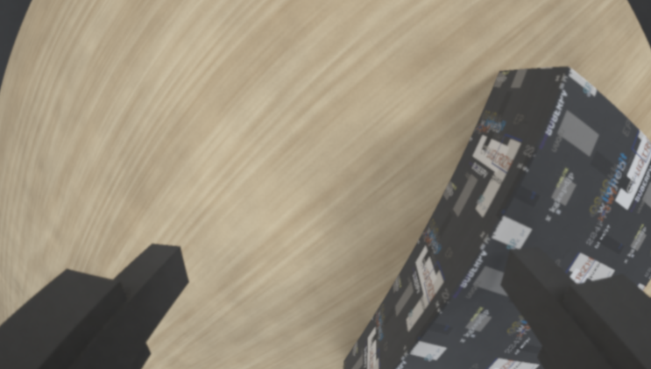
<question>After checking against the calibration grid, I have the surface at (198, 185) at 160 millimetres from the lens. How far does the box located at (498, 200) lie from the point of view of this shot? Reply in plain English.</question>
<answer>90 millimetres from the camera.</answer>
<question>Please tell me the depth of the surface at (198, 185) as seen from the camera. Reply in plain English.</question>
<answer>The camera is 160 millimetres from the surface at (198, 185).</answer>
